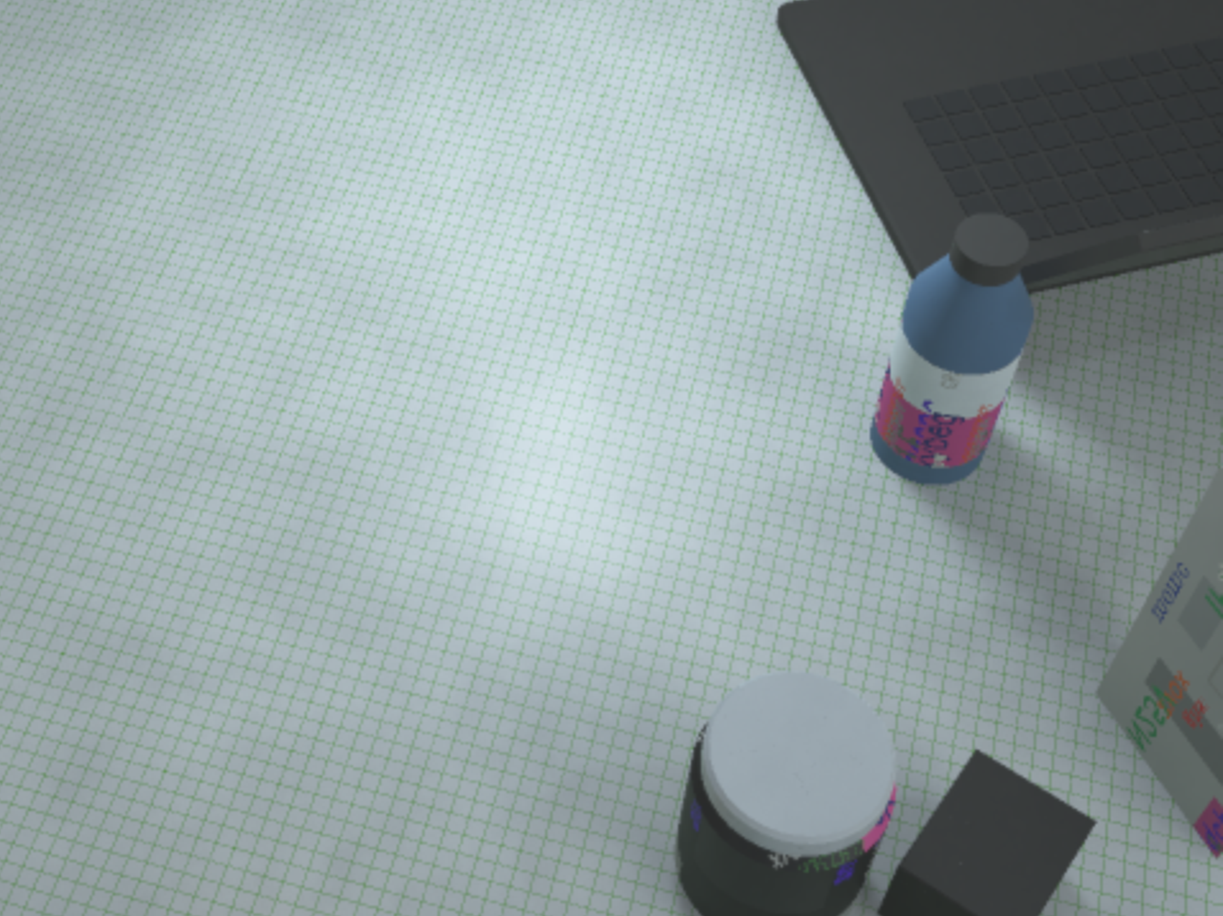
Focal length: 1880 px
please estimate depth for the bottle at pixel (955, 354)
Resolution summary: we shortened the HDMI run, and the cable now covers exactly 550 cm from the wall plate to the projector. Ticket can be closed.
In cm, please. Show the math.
Real size ≈ 5.3 cm
Edges: (899, 329), (1015, 368)
Size in the image = √((1015 − 899)² + (368 − 329)²) = 122 px
Depth = focal length × real size / size in the image = 1880 × 5.3 / 122 = 81.7 cm
